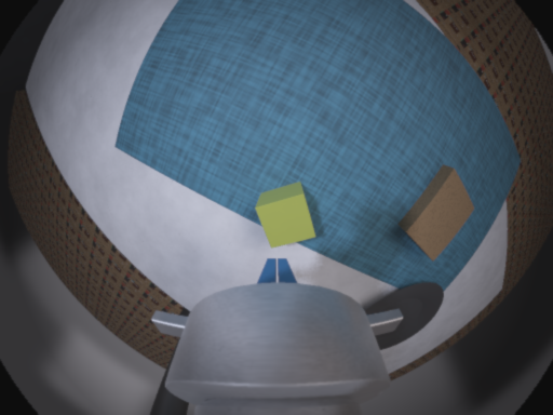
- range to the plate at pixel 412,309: 28.5 cm.
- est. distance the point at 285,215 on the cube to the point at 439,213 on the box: 19.9 cm.
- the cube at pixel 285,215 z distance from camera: 17.7 cm.
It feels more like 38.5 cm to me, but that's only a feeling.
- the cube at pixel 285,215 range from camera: 17.7 cm.
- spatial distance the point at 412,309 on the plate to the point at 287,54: 45.8 cm.
